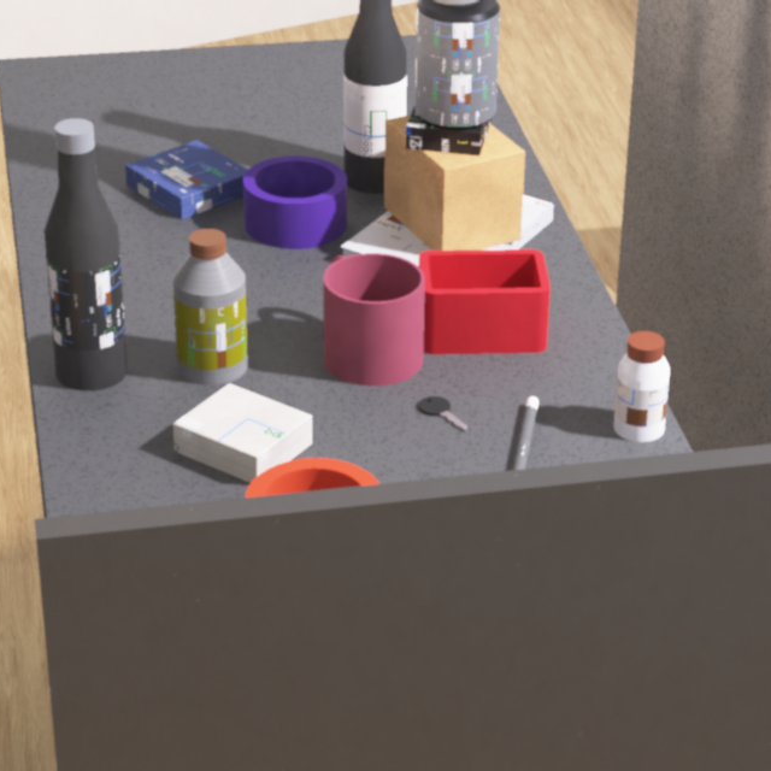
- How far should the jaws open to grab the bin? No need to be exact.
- 0.1 metres
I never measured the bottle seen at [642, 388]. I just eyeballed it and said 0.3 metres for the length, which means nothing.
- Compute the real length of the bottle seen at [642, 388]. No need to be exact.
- 0.1 metres
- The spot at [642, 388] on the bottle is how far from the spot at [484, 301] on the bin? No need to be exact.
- 0.2 metres
